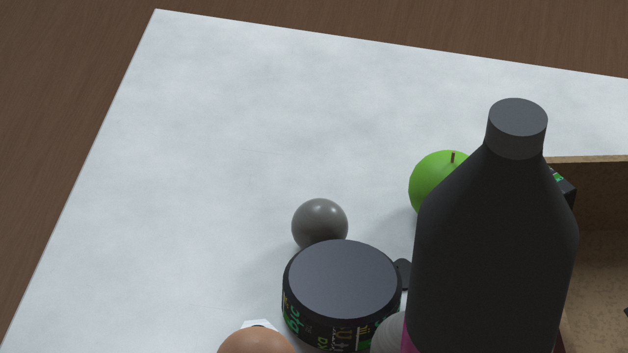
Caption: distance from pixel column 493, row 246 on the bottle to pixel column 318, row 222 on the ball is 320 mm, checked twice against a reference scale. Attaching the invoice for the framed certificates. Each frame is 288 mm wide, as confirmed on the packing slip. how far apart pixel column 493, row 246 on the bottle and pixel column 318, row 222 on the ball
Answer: 320 mm
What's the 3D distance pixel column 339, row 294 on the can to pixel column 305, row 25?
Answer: 1322 mm
